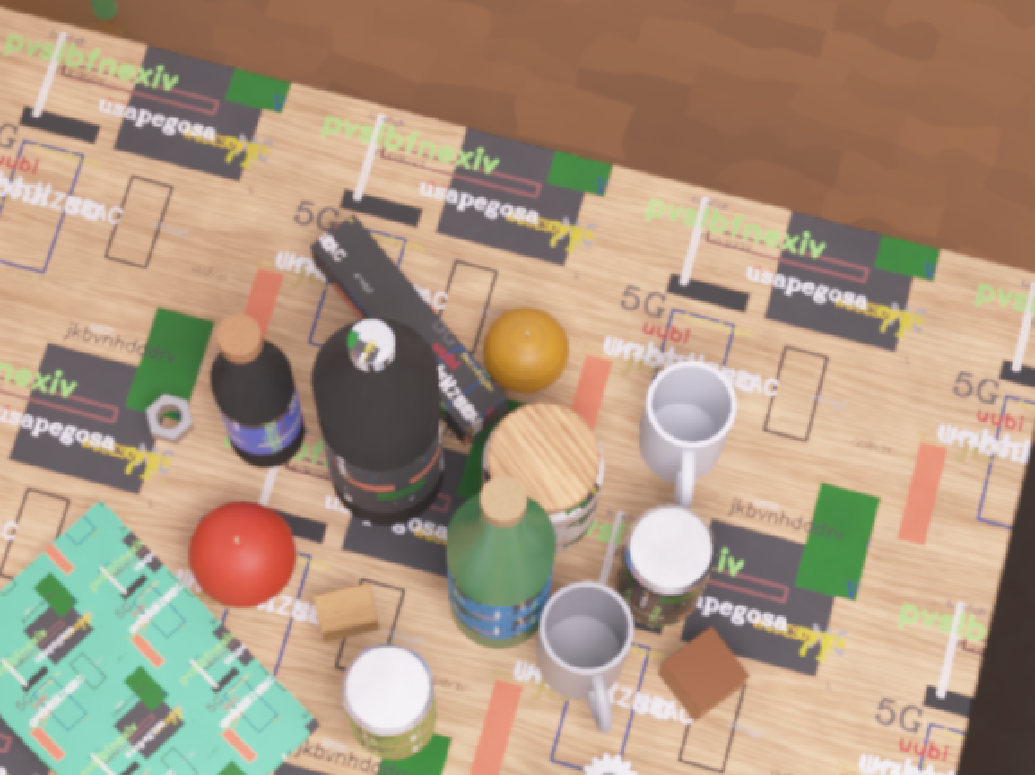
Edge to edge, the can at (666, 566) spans 0.06 m.
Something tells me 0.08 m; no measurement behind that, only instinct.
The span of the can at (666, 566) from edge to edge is 0.06 m.
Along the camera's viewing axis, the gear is 1.78 m out.
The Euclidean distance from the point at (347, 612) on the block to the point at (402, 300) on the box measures 0.25 m.
